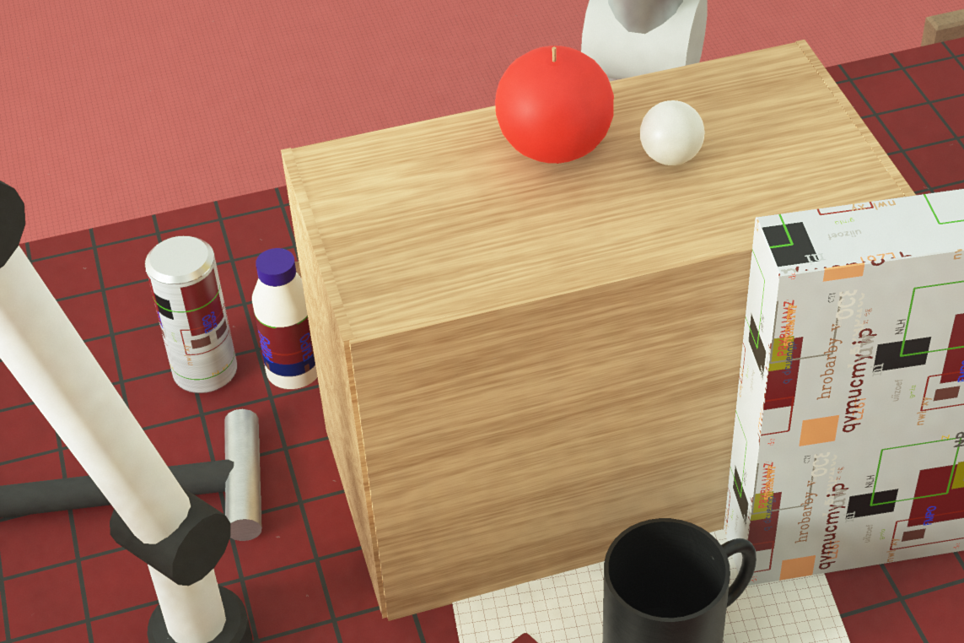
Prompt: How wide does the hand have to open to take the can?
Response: Maybe 5.2 centimetres.

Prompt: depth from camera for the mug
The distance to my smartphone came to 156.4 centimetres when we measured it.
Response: Approximately 120.9 centimetres.

